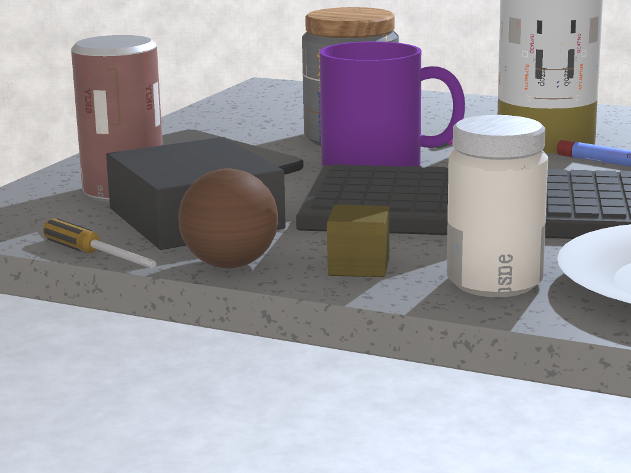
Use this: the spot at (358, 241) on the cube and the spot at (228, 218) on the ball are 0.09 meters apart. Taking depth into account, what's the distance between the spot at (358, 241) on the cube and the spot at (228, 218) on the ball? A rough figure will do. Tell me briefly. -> According to the information above, 0.09 meters.
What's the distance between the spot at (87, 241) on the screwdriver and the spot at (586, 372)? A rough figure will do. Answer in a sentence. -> It comes to 0.37 meters.
